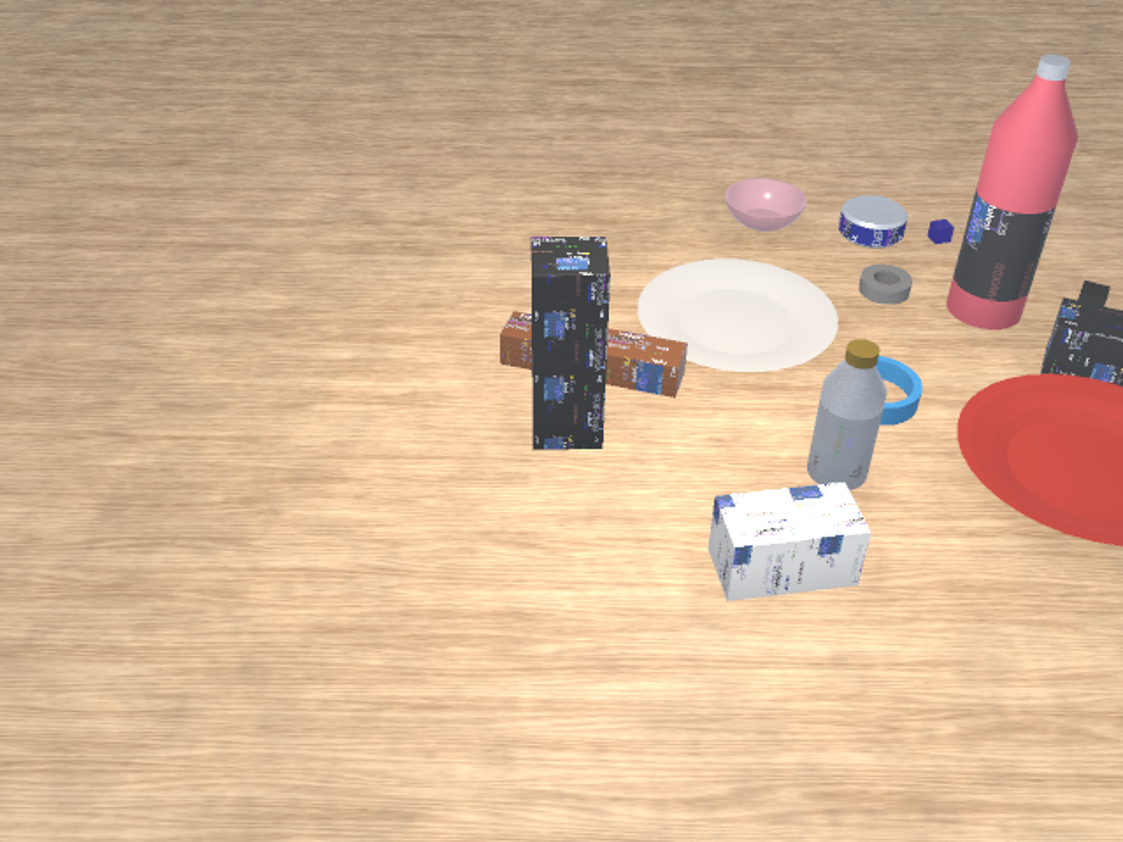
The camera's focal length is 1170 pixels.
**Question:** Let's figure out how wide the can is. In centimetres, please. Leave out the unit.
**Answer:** 8

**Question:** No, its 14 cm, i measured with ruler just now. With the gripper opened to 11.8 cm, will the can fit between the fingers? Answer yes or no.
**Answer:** no

